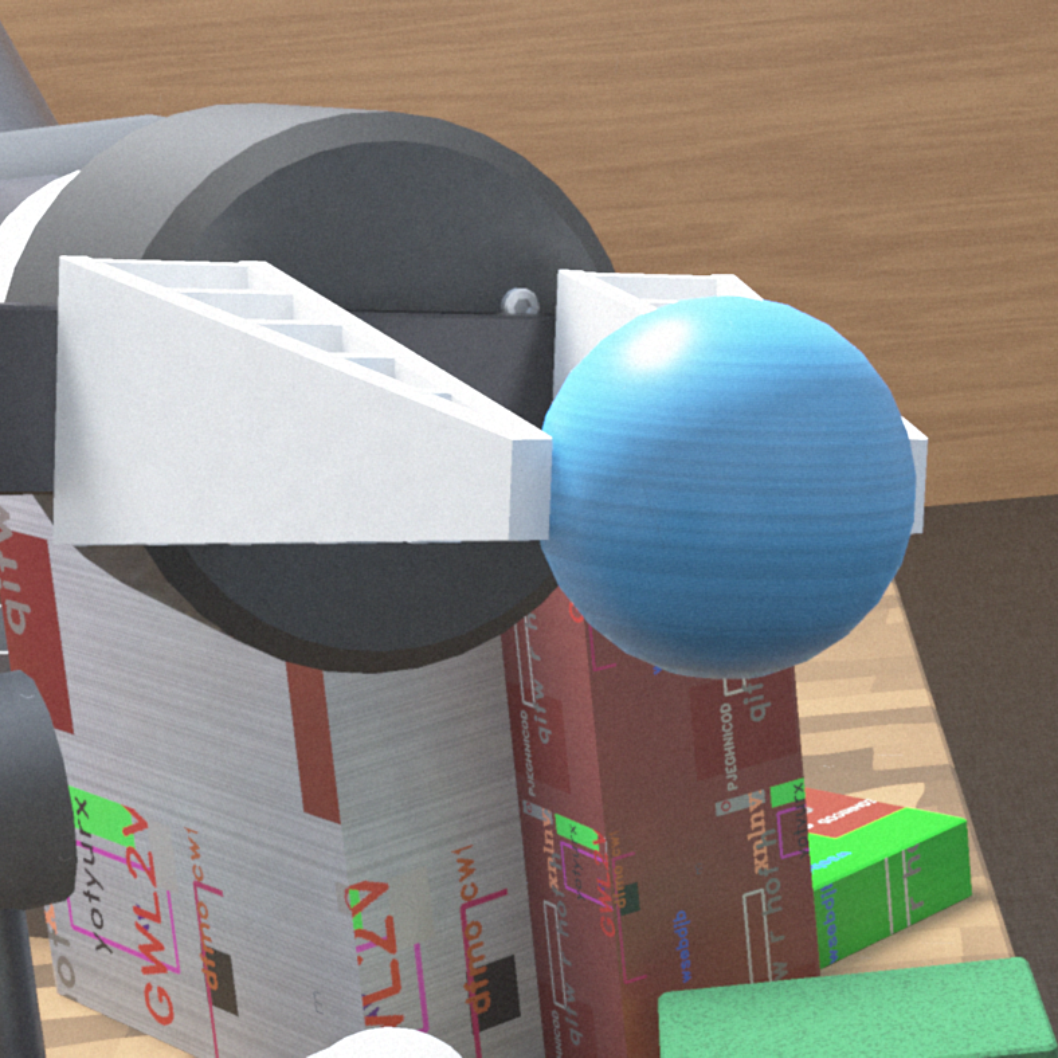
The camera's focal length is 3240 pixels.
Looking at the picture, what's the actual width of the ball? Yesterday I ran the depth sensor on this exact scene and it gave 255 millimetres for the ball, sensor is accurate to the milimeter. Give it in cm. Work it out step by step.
Distance from the camera: about 25.5 cm (given)
Endpoints: (551, 483), (914, 491)
Apparent size = sqrt((914 - 551)^2 + (491 - 483)^2) = 363 px
Real size = distance from the camera * apparent size / focal length = 25.5 * 363 / 3240 = 2.9 cm
